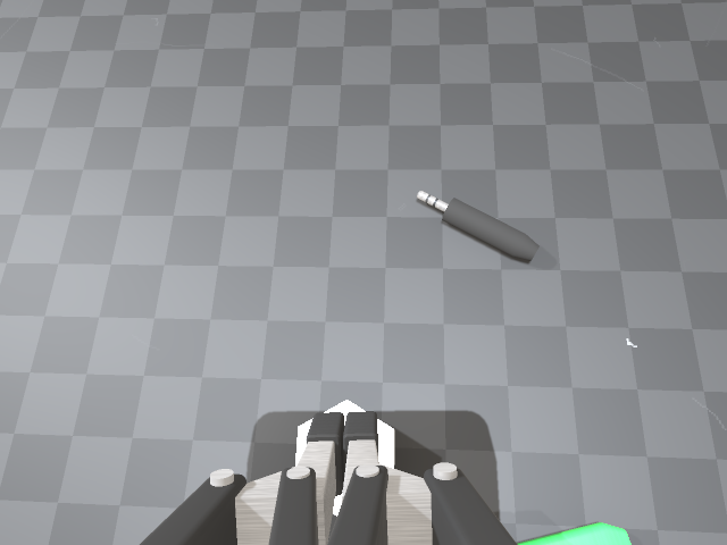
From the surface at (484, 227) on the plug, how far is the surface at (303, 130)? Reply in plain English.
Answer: The straight-line distance between the surface at (484, 227) on the plug and the surface at (303, 130) is 94 mm.
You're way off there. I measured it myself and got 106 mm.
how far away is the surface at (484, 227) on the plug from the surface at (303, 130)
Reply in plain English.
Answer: In the real scene, the surface at (484, 227) on the plug and the surface at (303, 130) are separated by 106 mm, point to point.
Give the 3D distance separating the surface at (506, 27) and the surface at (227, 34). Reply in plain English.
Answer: Taking depth into account, the surface at (506, 27) and the surface at (227, 34) are 153 mm apart.
